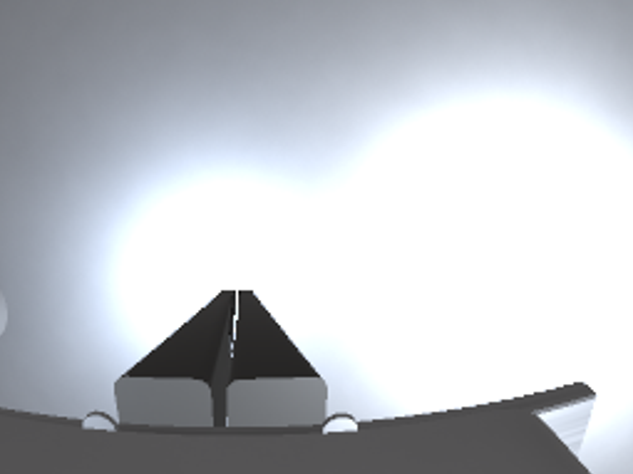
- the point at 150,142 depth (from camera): 23.4 cm
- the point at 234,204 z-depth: 23.8 cm
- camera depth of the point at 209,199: 23.9 cm
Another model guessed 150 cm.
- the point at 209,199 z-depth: 23.9 cm
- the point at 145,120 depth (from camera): 23.2 cm
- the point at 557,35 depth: 21.2 cm
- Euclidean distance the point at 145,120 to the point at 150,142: 1.2 cm
